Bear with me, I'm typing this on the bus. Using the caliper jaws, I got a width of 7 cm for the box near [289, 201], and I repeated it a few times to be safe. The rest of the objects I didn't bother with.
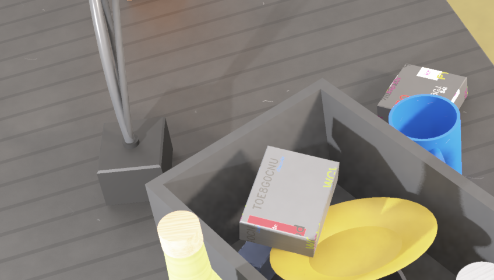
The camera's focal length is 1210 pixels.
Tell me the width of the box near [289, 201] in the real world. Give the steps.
Real span = 7.0 cm, as given
Answer: 7.0 cm
